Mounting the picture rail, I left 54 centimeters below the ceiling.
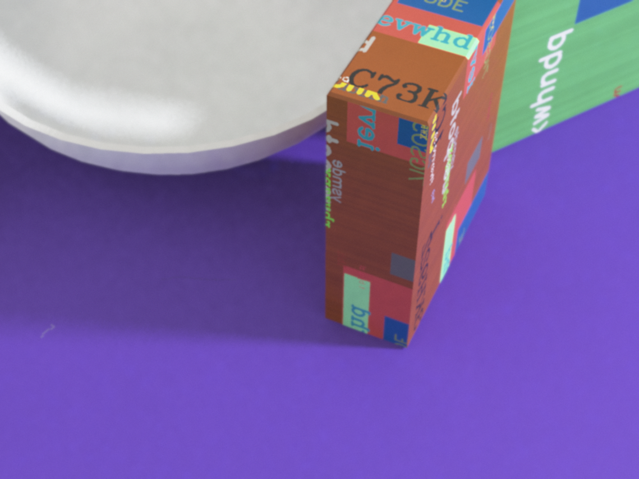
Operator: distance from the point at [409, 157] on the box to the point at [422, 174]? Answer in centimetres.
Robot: ~0.6 centimeters
